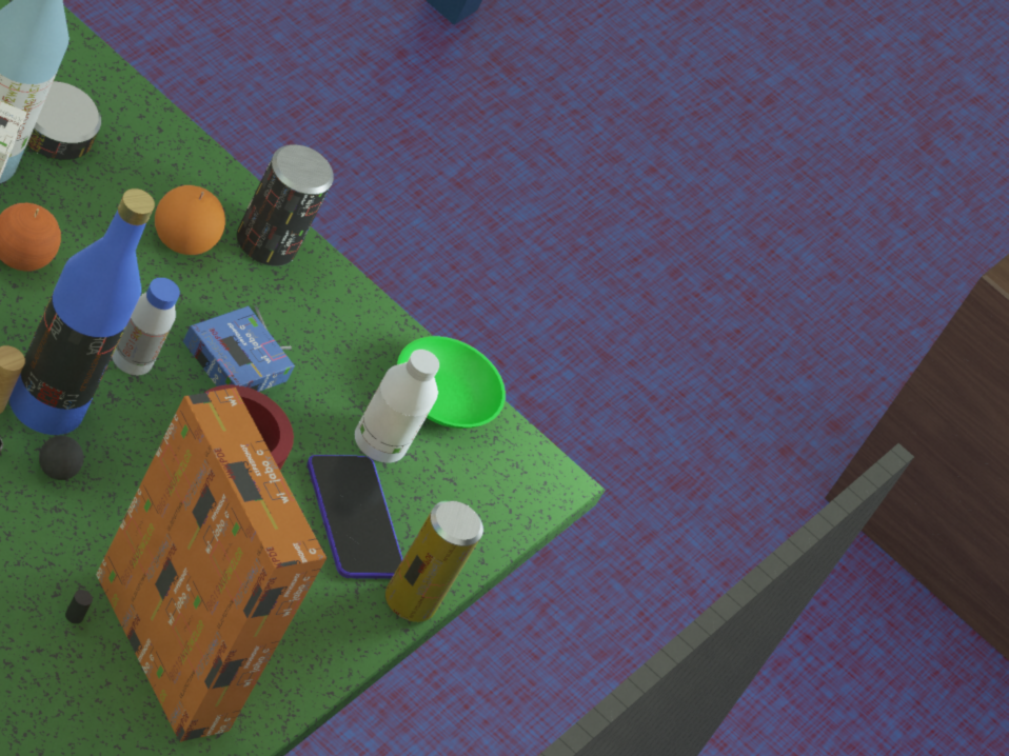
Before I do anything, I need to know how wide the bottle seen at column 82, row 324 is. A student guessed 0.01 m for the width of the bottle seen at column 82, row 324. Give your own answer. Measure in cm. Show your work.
Distance ~ 360.3 cm
Edge pixels: (53, 294), (124, 327)
Span in the image = sqrt((124 - 53)**2 + (327 - 294)**2) = 78 px
Focal length ~ 3850 px
True span = distance * span in the image / focal length = 360.3 * 78 / 3850 = 7.3 cm
